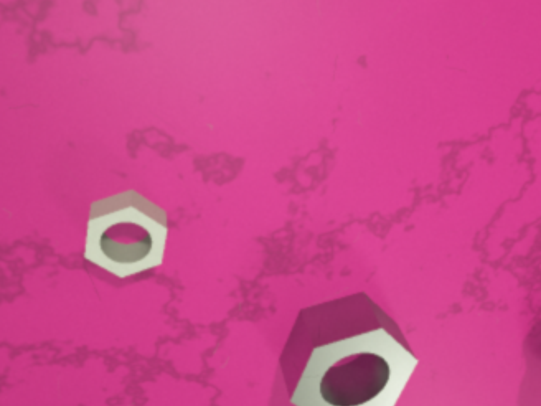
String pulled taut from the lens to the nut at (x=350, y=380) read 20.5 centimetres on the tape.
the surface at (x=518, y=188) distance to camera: 19 centimetres
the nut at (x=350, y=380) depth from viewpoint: 20.5 centimetres
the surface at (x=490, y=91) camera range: 17.1 centimetres
